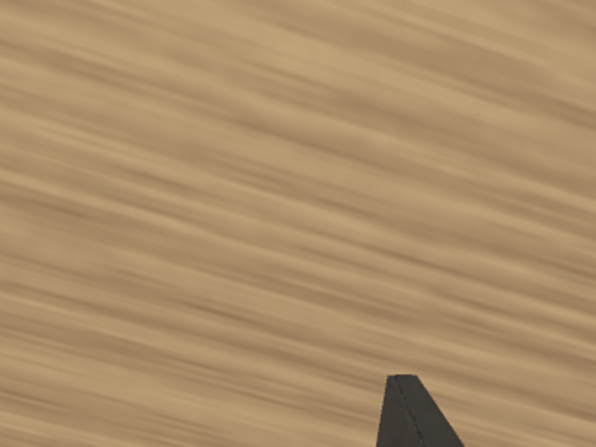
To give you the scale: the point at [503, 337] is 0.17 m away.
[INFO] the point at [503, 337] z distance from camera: 0.17 m.
